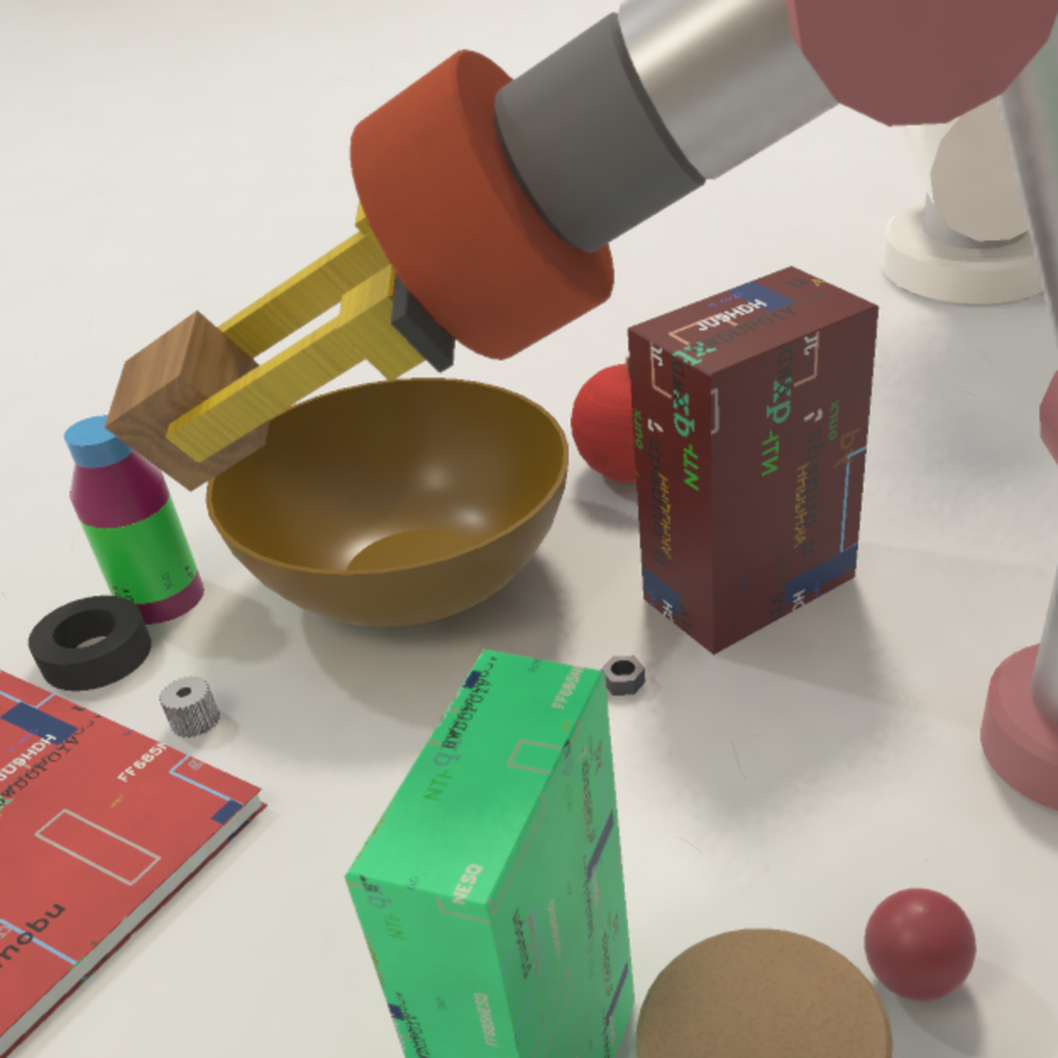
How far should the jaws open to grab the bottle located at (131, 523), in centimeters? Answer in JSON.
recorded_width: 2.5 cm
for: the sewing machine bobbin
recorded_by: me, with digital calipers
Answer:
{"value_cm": 4.6}
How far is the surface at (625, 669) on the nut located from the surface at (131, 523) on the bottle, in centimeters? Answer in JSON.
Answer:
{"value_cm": 26.9}
